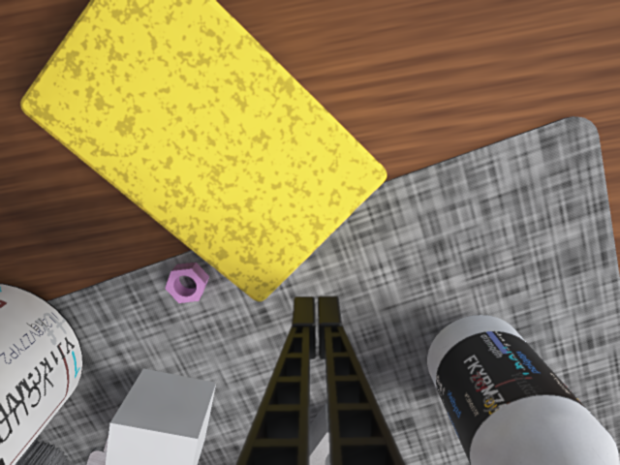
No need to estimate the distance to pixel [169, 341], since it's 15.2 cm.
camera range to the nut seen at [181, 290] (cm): 14.3
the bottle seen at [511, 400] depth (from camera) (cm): 11
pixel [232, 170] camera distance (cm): 10.7
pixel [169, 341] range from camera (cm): 15.2
